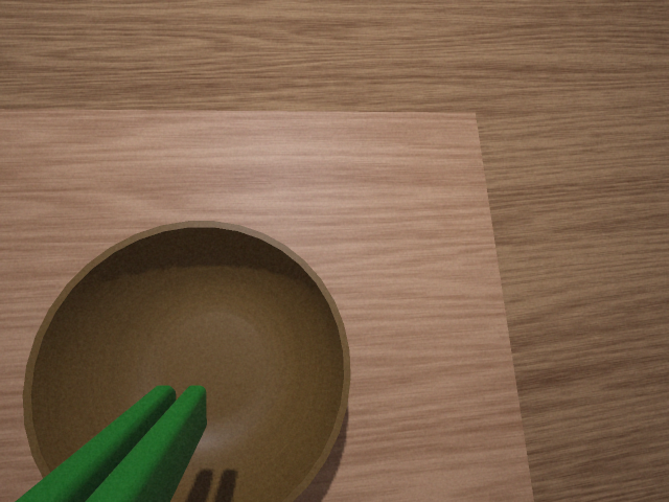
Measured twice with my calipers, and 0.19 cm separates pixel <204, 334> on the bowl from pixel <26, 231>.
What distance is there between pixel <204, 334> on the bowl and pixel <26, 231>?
About 10.9 cm, going by the photo. Is 0.19 cm a typo?
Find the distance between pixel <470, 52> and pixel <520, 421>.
23.5 cm
